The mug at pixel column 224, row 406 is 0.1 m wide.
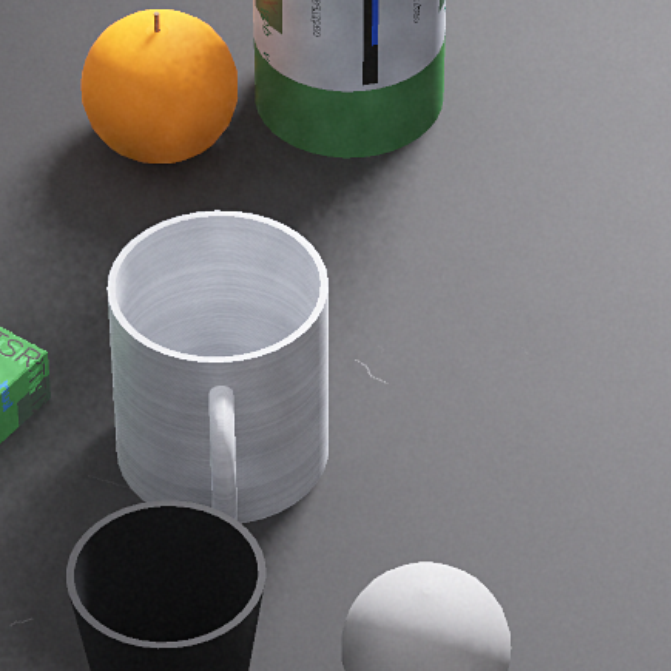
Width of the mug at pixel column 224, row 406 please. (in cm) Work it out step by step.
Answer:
Physical span ~ 10.0 cm (as stated)
No estimate is needed, so the answer is 10.0 cm.
